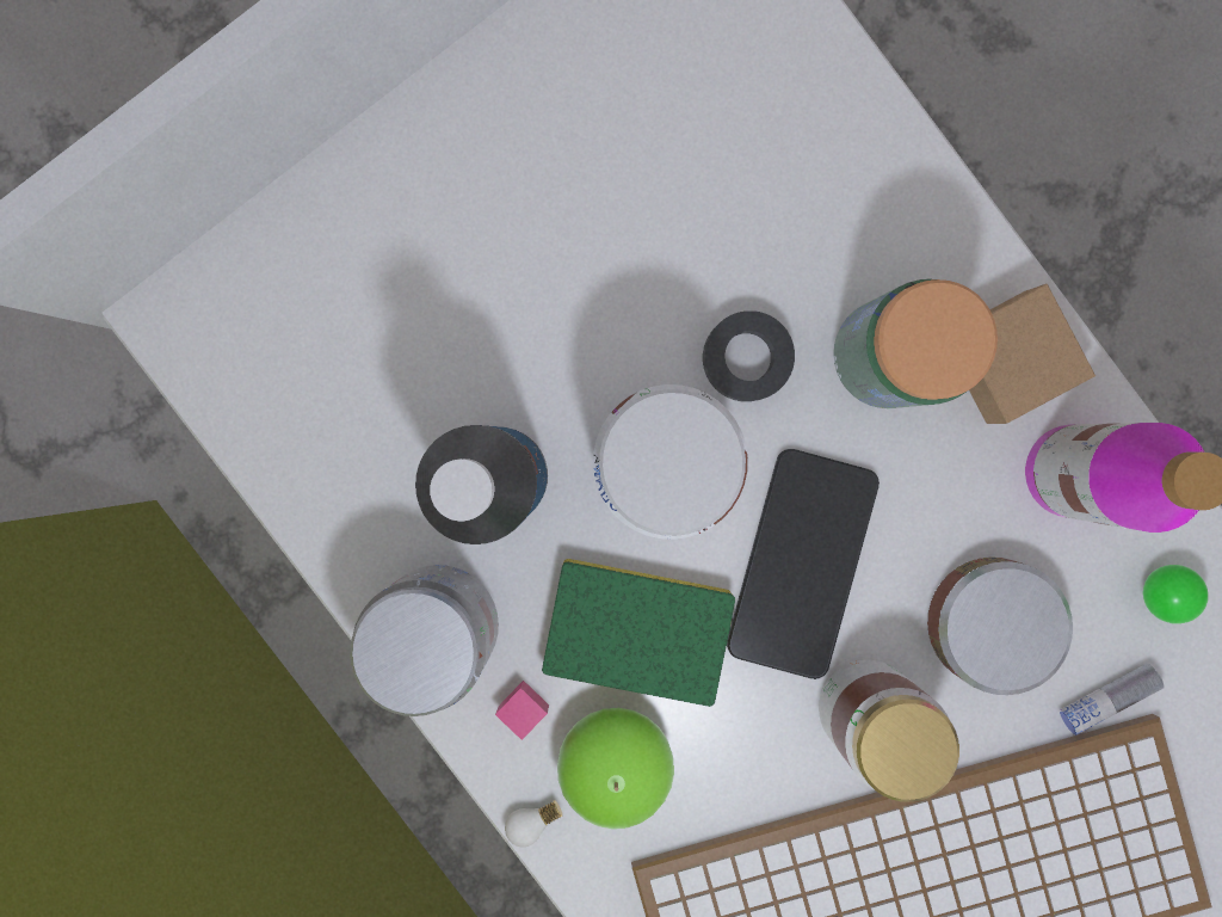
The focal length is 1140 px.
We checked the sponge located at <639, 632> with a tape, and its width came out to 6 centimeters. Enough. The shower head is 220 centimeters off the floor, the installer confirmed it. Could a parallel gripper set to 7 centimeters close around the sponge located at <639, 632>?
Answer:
Yes
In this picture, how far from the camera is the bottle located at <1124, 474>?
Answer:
49 centimeters
